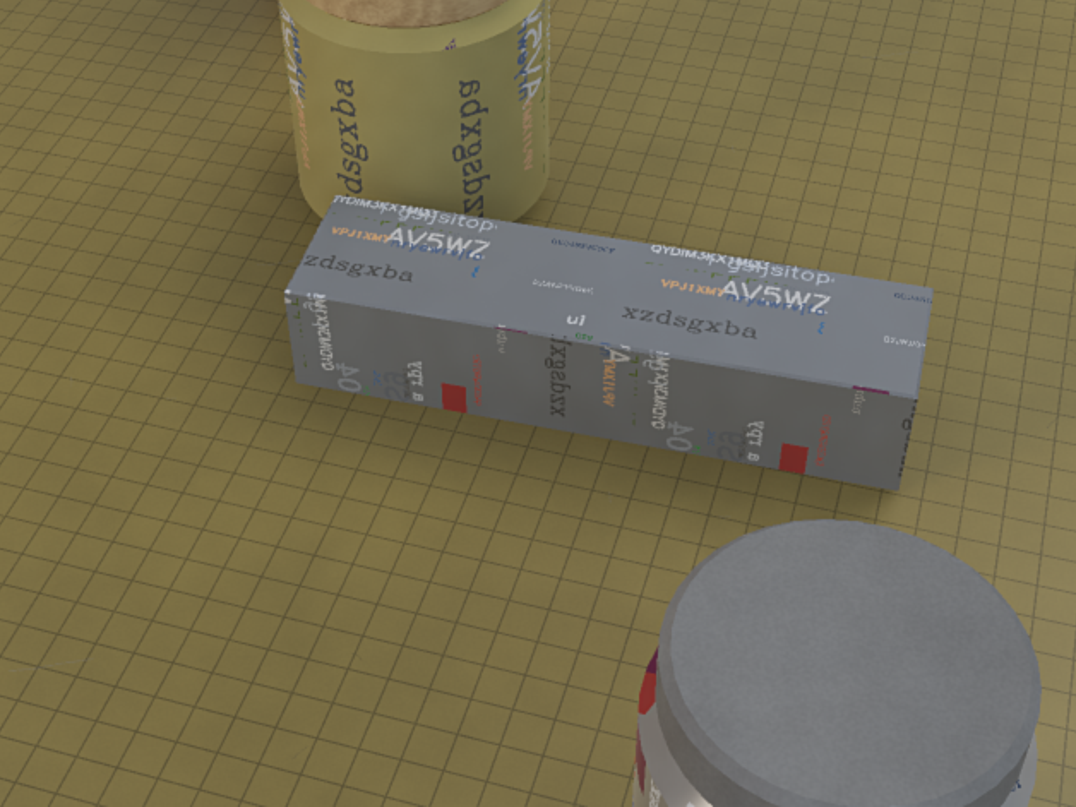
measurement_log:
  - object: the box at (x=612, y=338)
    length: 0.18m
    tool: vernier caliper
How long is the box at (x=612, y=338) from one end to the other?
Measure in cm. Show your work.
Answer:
Actual size = 18.0 cm (given)
No estimate is needed, so the answer is 18.0 cm.
